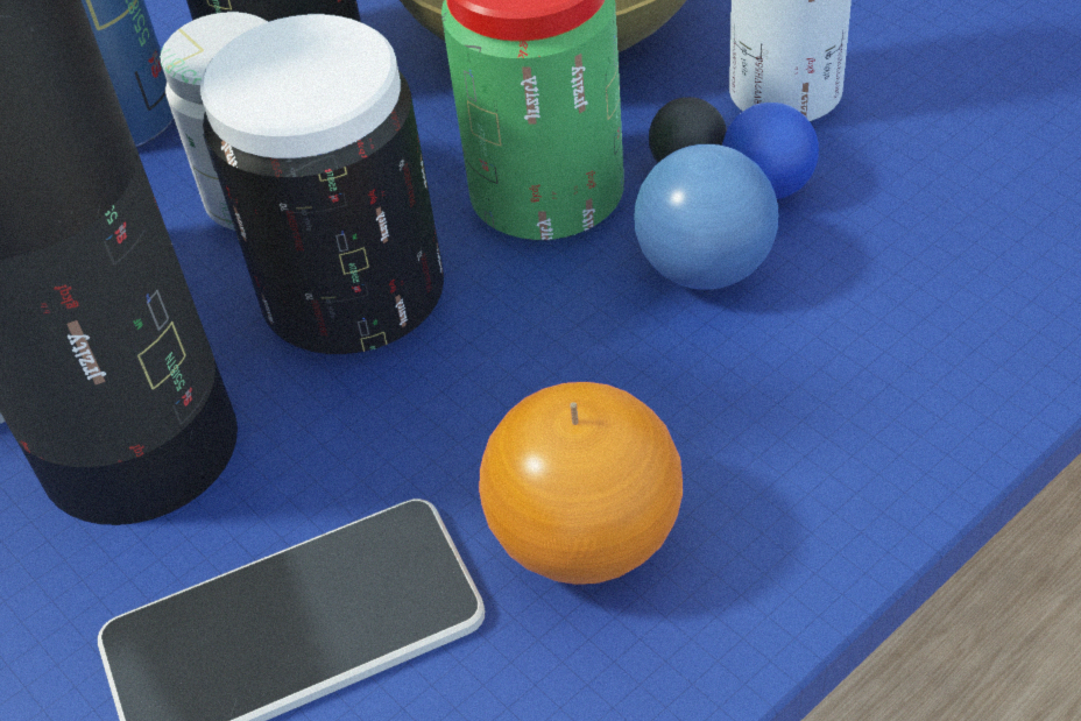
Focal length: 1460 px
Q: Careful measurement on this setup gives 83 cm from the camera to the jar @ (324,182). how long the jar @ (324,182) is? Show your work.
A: Depth = 83.0 cm (given)
Edges: (277, 20), (382, 345)
Size in pixels = √((382 - 277)² + (345 - 20)²) = 342 px
Physical size = depth · size in pixels / focal length = 83.0 · 342 / 1460 = 19.4 cm
